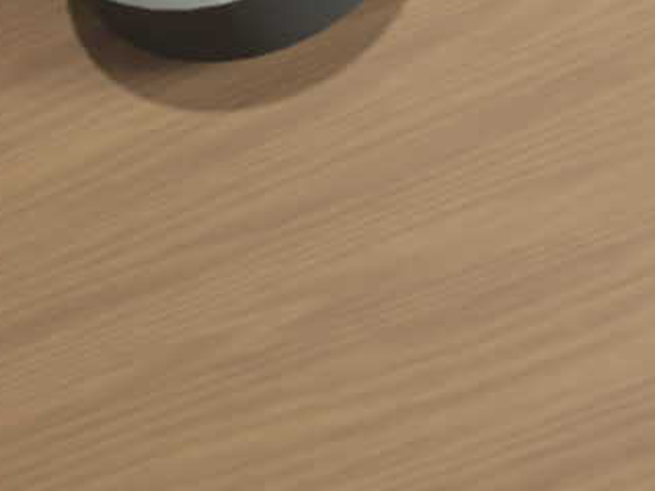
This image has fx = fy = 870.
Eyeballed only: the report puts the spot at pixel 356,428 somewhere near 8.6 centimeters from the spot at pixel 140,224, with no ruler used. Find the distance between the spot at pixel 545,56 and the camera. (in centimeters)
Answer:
Maybe 20.5 centimeters.
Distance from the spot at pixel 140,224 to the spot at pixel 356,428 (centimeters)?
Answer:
approx 7.4 centimeters
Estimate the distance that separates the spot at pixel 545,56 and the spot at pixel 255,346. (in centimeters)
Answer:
Straight line: 9.6 centimeters.
